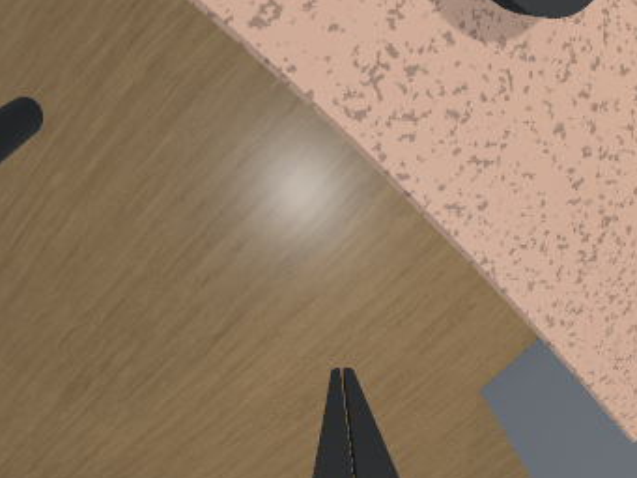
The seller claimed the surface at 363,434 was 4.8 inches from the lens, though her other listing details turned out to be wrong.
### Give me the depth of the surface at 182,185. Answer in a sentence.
The camera is 43.5 inches from the surface at 182,185.

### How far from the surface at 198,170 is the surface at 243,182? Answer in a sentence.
That's roughly 4 inches.

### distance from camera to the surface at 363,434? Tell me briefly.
5.2 inches, roughly.

